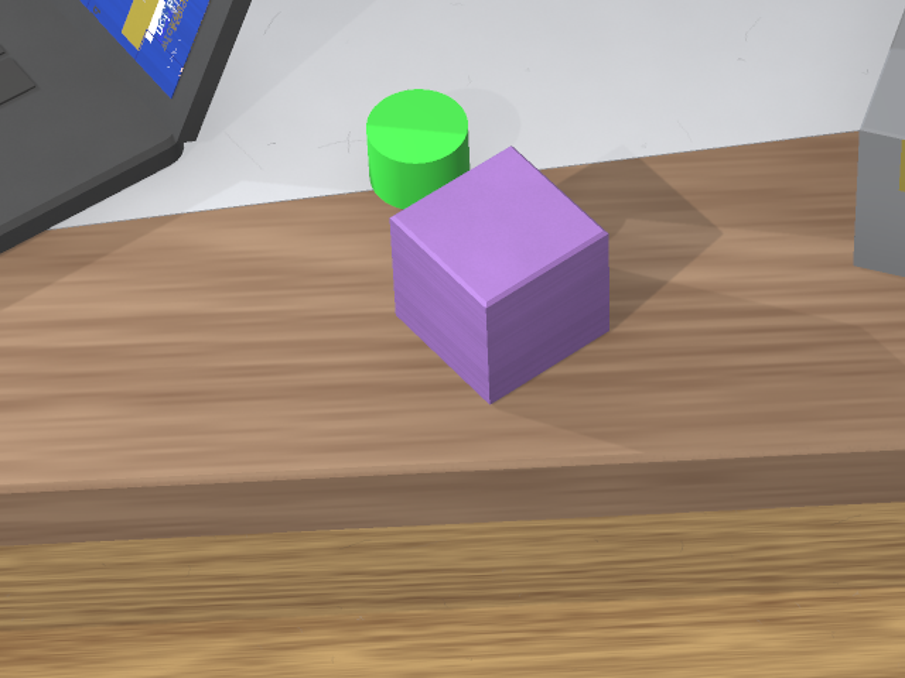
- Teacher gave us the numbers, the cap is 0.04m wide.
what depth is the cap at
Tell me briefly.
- The z-distance from the camera to the cap is 1.89m.
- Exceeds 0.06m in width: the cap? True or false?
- false
